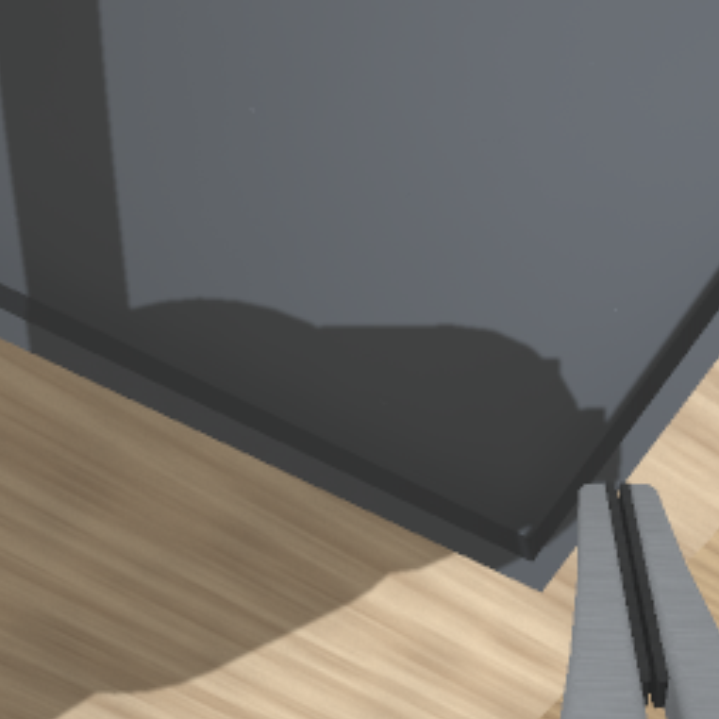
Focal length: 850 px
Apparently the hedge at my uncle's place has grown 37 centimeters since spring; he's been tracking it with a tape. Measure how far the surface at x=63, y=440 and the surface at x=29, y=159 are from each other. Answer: approx. 6.9 centimeters
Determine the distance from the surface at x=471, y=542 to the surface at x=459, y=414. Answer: approx. 3 centimeters
